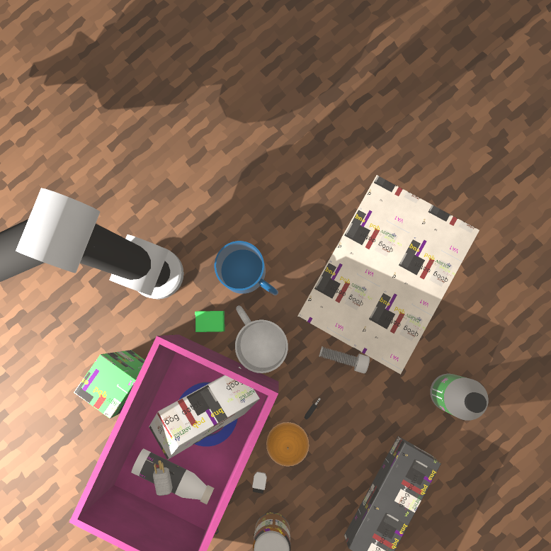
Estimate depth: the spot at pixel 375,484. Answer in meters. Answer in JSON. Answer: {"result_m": 1.162}
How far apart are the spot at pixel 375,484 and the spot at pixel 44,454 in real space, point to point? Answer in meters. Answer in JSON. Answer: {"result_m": 0.592}
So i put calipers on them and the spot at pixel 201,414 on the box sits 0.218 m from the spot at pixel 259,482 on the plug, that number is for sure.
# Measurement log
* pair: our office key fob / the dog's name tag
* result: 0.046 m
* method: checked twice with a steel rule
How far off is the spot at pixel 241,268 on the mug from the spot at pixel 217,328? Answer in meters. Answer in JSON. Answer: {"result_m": 0.119}
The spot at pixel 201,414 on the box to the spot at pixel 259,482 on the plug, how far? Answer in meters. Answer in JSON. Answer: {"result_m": 0.218}
